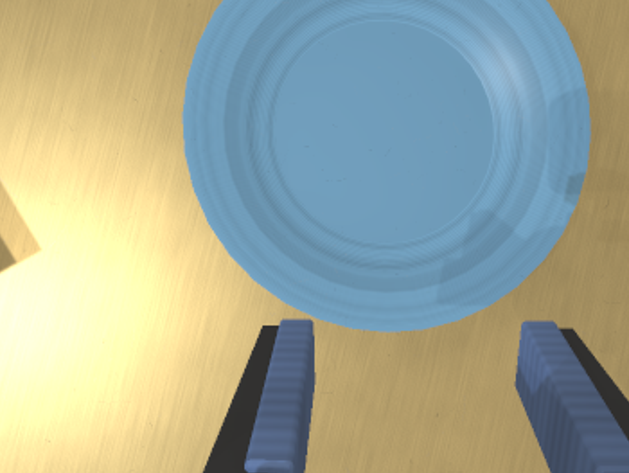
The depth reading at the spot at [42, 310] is 32 centimetres.
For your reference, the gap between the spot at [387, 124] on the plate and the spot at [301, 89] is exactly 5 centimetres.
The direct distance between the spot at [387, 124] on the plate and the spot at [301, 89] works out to 5 centimetres.
